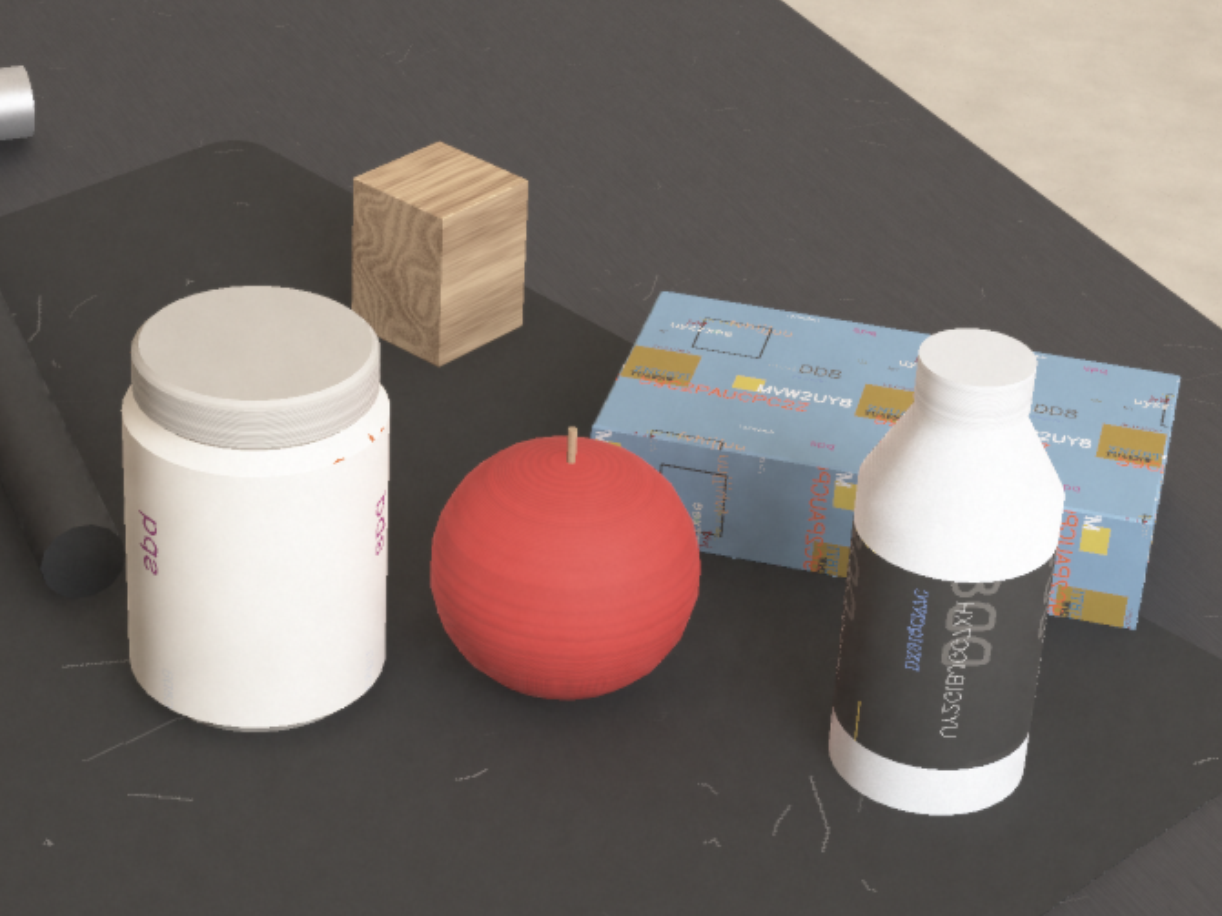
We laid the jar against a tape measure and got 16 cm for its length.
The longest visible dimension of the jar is 16 cm.
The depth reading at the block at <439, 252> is 134 cm.
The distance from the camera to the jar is 107 cm.
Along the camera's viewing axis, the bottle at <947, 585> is 106 cm out.
